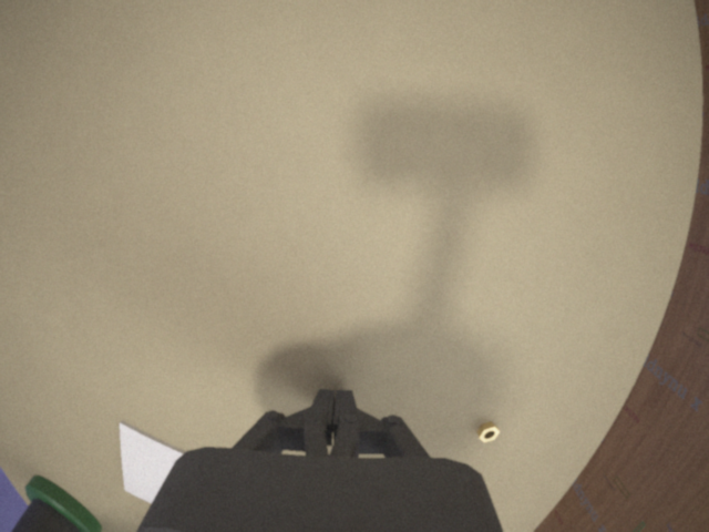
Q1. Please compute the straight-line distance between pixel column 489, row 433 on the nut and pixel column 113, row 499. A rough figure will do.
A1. about 28 centimeters

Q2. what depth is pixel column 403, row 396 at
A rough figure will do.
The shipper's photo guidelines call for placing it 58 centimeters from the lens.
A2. about 14 centimeters

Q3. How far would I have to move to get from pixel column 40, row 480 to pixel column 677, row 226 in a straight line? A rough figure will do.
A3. about 52 centimeters

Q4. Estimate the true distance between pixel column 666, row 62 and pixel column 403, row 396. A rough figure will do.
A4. about 22 centimeters

